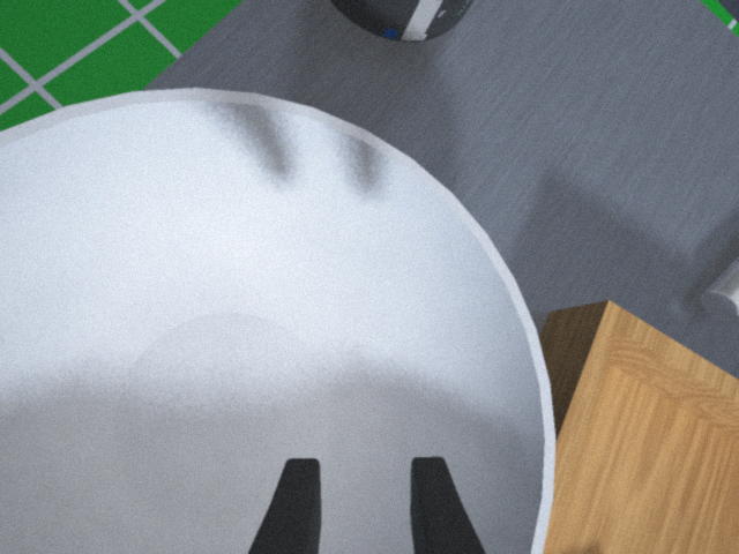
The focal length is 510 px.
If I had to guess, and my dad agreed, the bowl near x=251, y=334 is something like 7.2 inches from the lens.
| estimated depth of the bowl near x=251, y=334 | 6.2 inches |
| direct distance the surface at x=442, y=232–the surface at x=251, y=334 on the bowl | 2.7 inches |
